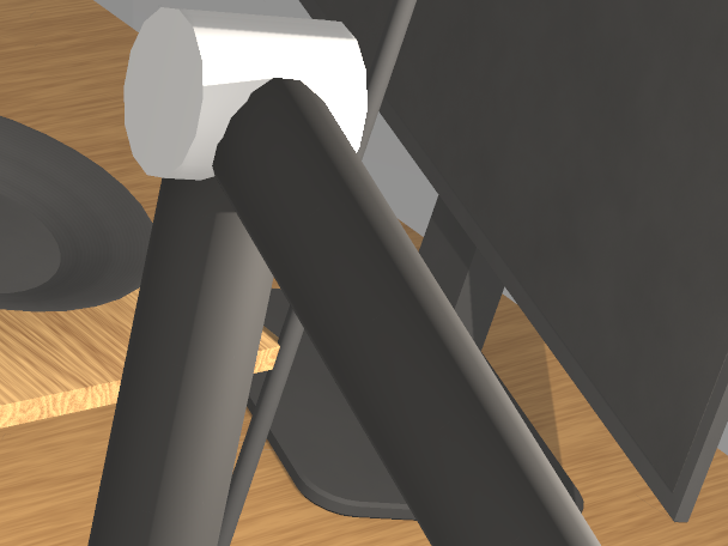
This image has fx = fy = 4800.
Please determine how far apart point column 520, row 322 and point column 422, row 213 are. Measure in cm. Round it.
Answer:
~221 cm
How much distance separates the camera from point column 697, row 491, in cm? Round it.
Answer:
~233 cm
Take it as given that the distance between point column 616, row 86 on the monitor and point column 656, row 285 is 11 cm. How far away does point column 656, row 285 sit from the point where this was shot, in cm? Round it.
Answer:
~231 cm
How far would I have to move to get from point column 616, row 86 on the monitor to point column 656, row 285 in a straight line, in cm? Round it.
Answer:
11 cm
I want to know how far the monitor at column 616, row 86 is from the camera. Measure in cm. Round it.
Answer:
~236 cm
